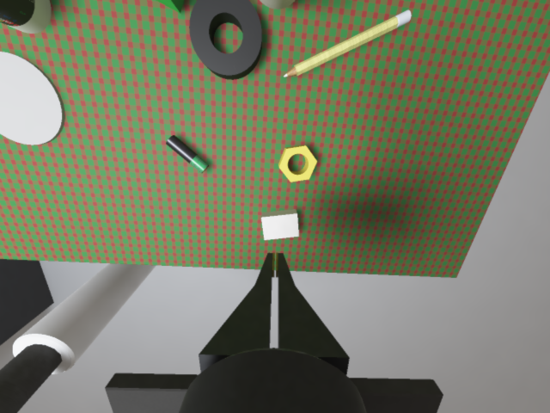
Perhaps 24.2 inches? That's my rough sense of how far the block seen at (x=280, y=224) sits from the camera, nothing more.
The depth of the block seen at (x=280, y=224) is 10.5 inches.
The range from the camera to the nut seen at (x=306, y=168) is 9.7 inches.
